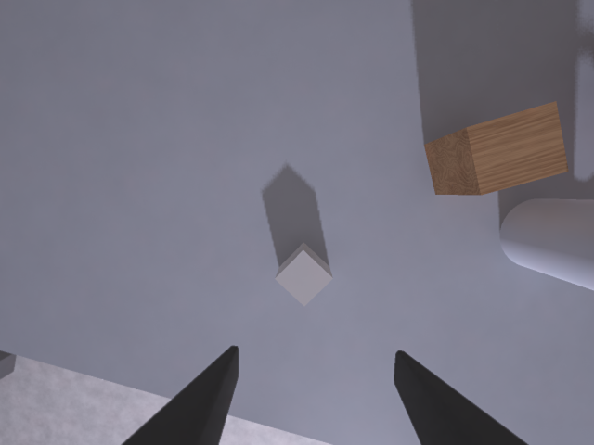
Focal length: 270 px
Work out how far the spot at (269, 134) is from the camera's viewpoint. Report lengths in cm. Approximately 25.1 cm.
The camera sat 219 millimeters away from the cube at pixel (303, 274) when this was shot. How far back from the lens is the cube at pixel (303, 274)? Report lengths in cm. 21.9 cm.
